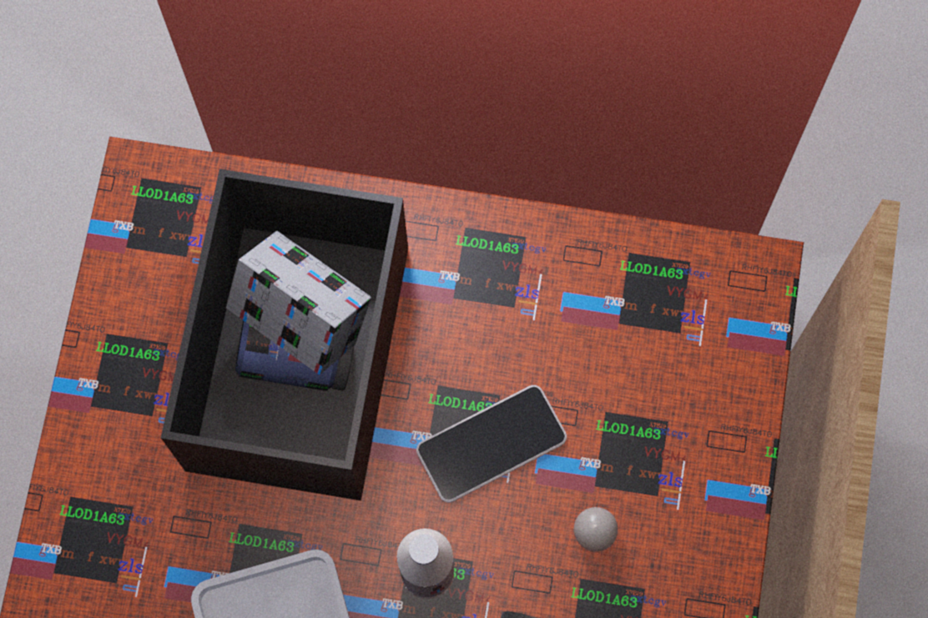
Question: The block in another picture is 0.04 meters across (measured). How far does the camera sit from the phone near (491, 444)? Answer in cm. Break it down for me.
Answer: Physical span ≈ 7.5 cm
Opposite edges: (476, 414), (506, 473)
Apparent span = √((506 - 476)² + (473 - 414)²) = 66 px
Focal length ≈ 1880 px
Distance = focal length × physical span / apparent span = 1880 × 7.5 / 66 = 213.6 cm
